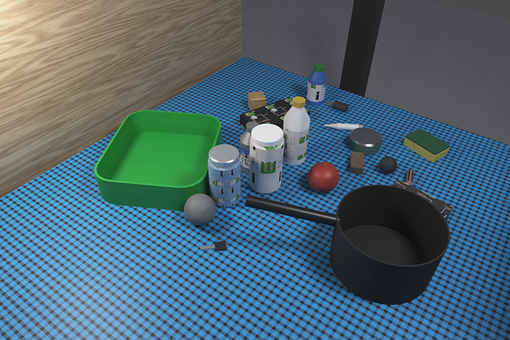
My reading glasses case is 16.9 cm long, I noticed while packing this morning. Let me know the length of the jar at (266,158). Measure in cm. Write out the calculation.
Distance ~ 94.7 cm
Edges: (265, 192), (267, 124)
Size in the image = sqrt((267 - 265)**2 + (192 - 124)**2) = 68 px
Focal length ~ 420 px
True size = distance * size in the image / focal length = 94.7 * 68 / 420 = 15.3 cm
